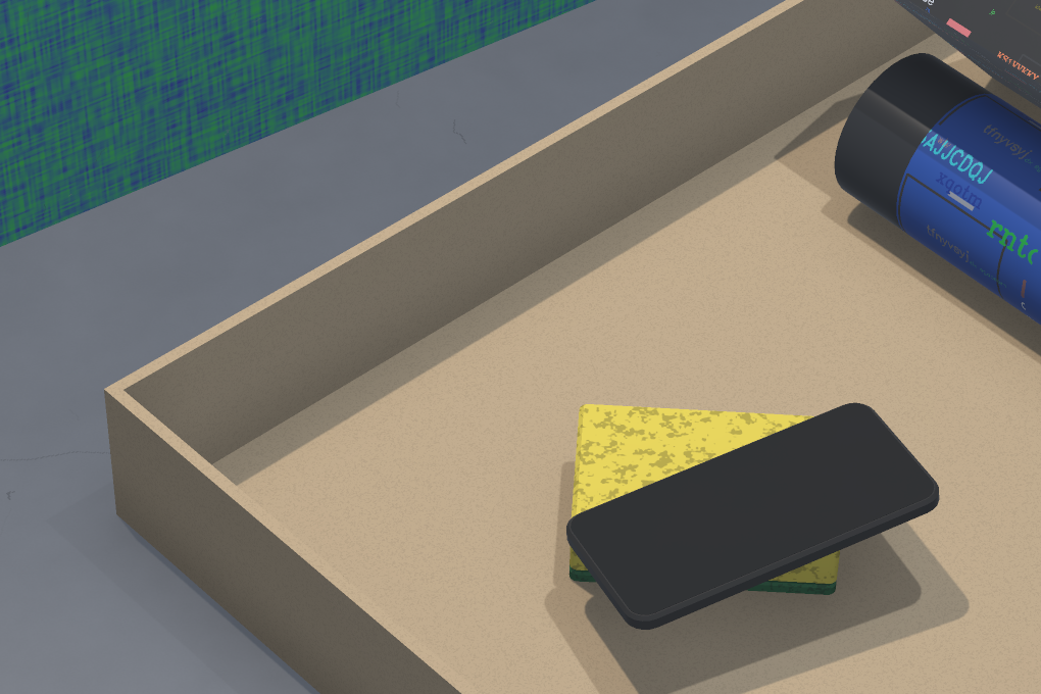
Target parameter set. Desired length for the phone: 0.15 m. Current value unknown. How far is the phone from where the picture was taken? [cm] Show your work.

Real size ≈ 14.6 cm
Edges: (595, 580), (906, 448)
Size in the image = √((906 - 595)² + (580 - 448)²) = 338 px
Focal length ≈ 3400 px
Distance = focal length × real size / size in the image = 3400 × 14.6 / 338 = 146.9 cm
